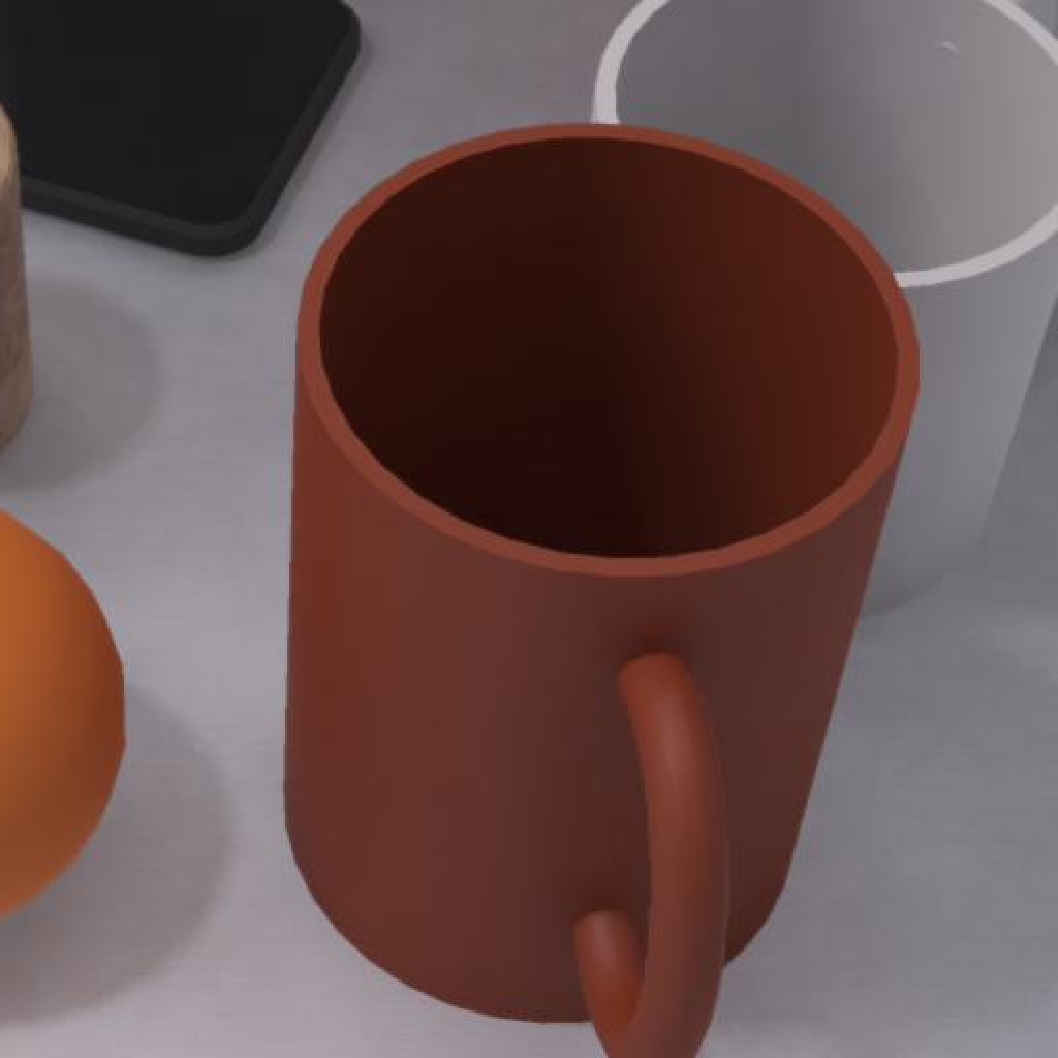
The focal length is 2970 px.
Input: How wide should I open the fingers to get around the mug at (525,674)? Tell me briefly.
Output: 8.1 centimetres wide.
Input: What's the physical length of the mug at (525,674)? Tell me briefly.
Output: About 13.7 centimetres, I think.
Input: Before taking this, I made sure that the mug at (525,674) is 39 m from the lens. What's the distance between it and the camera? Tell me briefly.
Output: About 39.3 centimetres, going by the photo. Is 39 m a typo?
